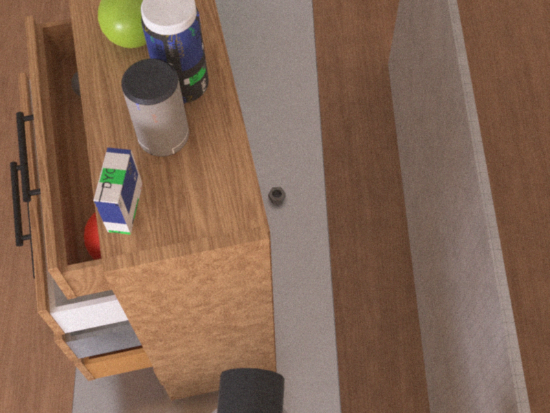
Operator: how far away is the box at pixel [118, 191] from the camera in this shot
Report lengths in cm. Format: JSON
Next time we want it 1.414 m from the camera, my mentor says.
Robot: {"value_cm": 89.4}
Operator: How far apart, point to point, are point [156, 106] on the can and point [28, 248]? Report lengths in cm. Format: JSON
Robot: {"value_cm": 157.6}
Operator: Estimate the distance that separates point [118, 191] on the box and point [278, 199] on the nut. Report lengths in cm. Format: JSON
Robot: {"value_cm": 78.8}
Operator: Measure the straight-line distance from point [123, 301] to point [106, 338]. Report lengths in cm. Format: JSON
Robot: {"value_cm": 20.9}
